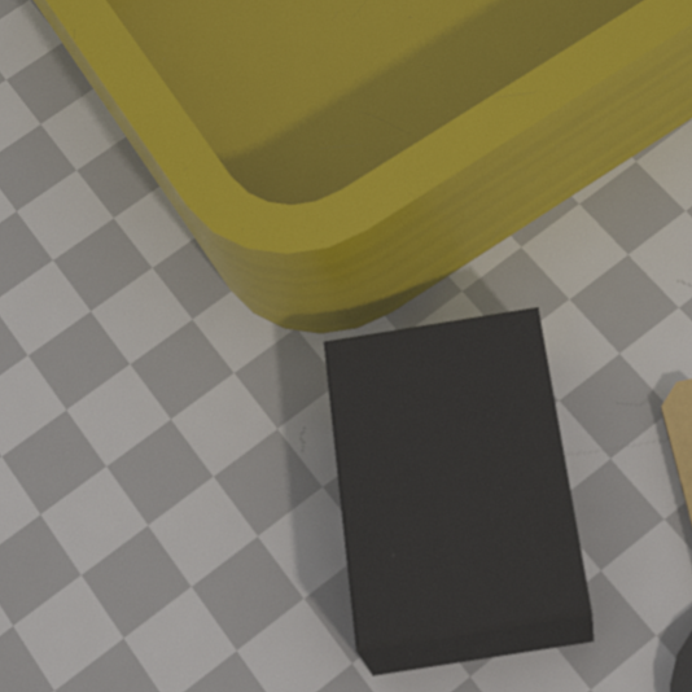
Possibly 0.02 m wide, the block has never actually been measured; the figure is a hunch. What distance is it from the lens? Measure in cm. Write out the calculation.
Actual size ≈ 2.9 cm
Edge pixels: (341, 509), (566, 474)
Size in the image = √((566 − 341)² + (509 − 474)²) = 228 px
Focal length ≈ 1560 px
Distance from the camera = focal length × actual size / size in the image = 1560 × 2.9 / 228 = 19.8 cm
